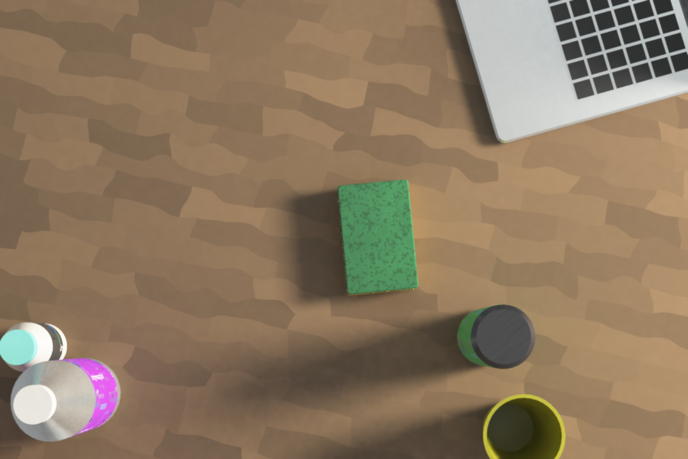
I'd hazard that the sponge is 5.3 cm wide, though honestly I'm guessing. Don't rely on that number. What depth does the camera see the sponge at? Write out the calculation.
Actual size: about 6.5 cm
Opposite edges: (342, 240), (413, 234)
Apparent size = sqrt((413 - 342)^2 + (240 - 234)^2) = 71 px
Focal length: about 1240 px
Distance from the camera = focal length * actual size / apparent size = 1240 * 6.5 / 71 = 113.5 cm
